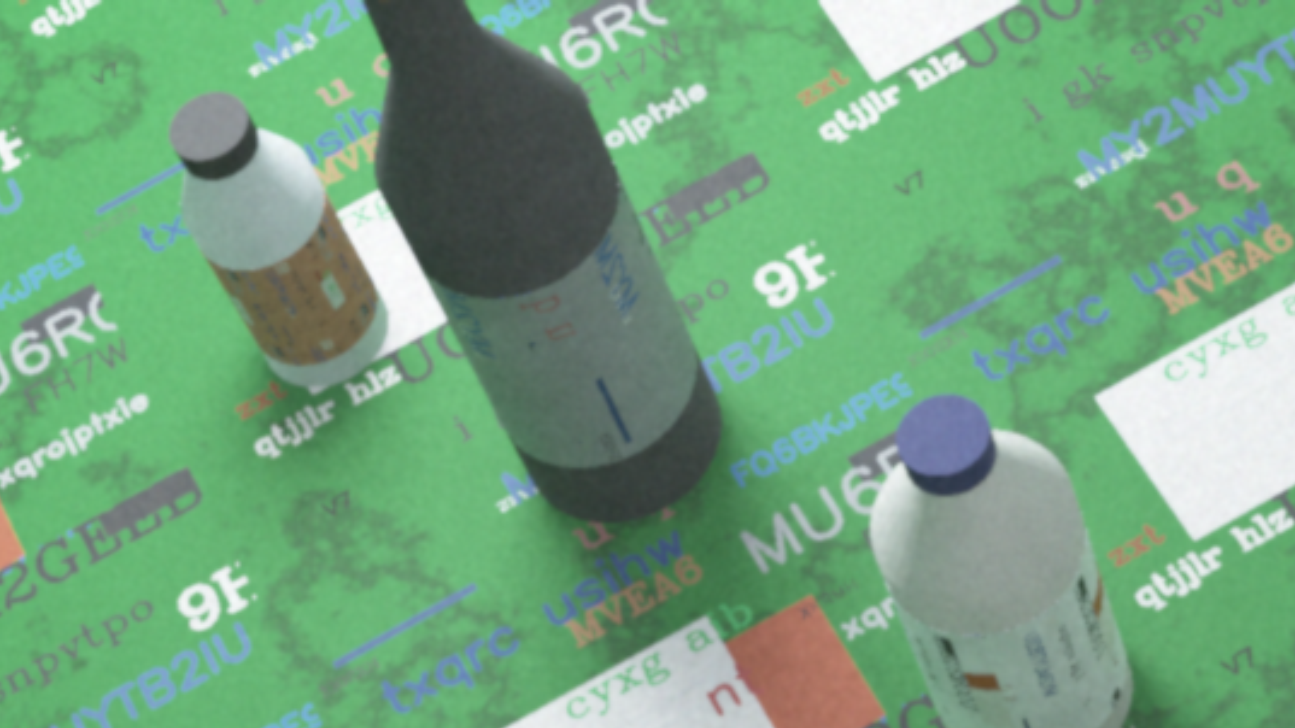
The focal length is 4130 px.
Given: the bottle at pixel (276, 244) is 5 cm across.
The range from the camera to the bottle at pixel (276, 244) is 152 cm.
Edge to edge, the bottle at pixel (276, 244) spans 5 cm.
